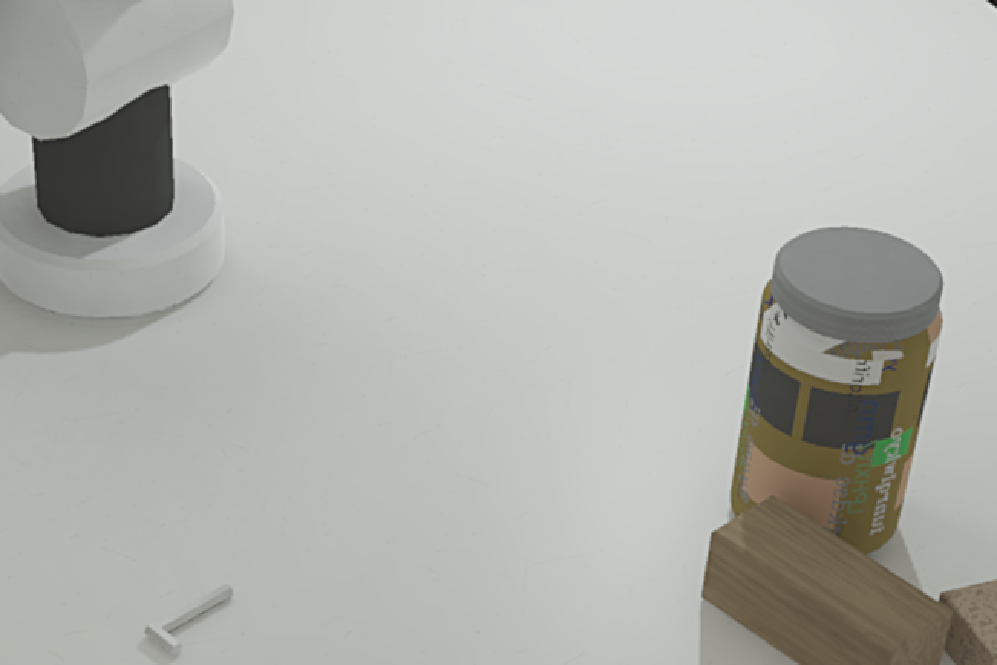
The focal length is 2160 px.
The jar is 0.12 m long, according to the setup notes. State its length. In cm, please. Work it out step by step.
Real size: about 12.0 cm (given)
Answer: 12.0 cm
